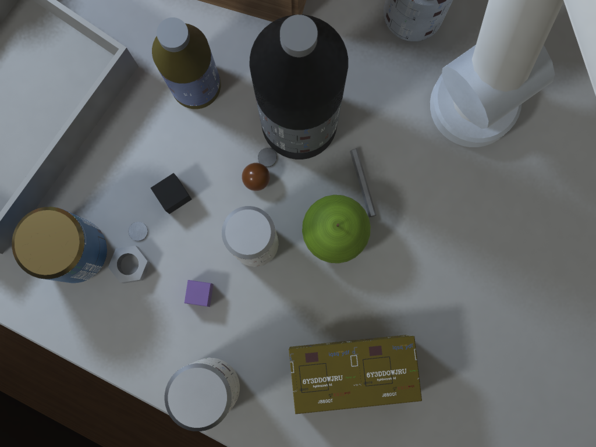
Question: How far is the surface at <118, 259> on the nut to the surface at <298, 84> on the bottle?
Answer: 34.4 cm

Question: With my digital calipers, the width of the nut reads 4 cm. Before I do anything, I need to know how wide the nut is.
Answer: 4 cm

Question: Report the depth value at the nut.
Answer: 90.7 cm

